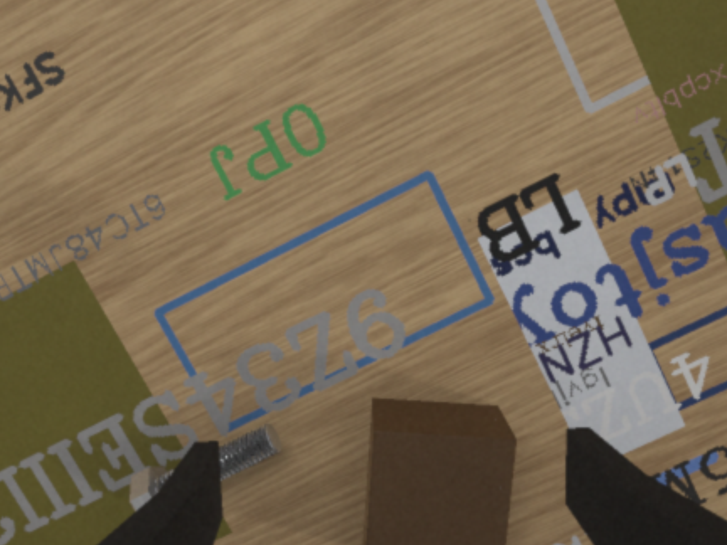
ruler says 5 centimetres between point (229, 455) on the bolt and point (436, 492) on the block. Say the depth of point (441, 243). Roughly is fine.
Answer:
16 centimetres
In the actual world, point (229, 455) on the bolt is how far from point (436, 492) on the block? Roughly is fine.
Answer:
5 centimetres
